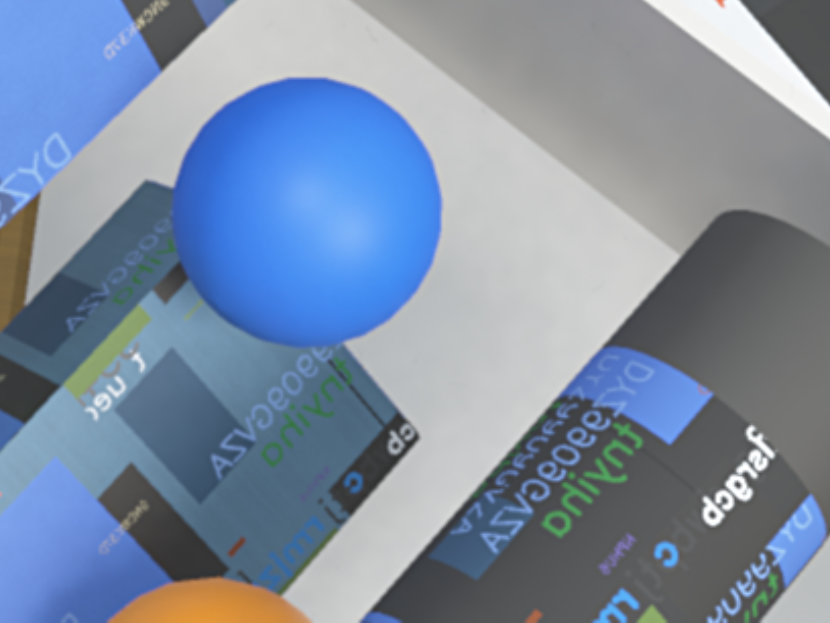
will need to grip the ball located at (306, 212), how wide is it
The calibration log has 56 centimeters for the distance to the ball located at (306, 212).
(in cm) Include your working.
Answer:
Distance = 56.0 cm (given)
Opposite edges: (211, 307), (401, 117)
Span in the image = sqrt((401 - 211)^2 + (307 - 117)^2) = 269 px
Focal length ≈ 2800 px
Physical span = distance * span in the image / focal length = 56.0 * 269 / 2800 = 5.4 cm
